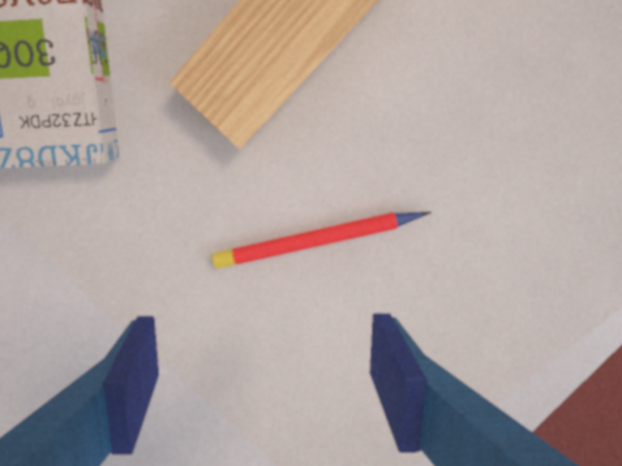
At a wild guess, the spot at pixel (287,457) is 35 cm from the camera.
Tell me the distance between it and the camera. 35.2 cm
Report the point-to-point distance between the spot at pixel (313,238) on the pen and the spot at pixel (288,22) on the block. 12 cm
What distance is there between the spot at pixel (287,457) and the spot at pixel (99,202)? 21.4 cm
